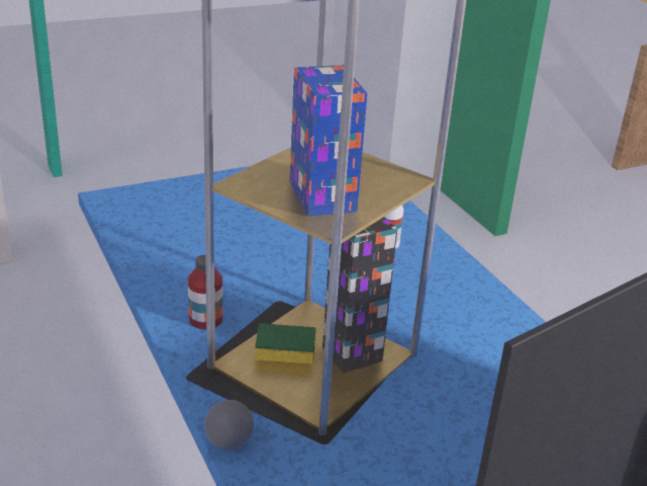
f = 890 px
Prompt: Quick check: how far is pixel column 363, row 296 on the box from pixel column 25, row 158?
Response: Straight line: 289.6 centimeters.

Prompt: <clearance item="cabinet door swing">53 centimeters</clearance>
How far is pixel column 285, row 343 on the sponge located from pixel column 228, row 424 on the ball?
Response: roughly 21.8 centimeters

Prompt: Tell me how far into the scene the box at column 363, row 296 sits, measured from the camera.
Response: The box at column 363, row 296 sits about 129.9 centimeters away.

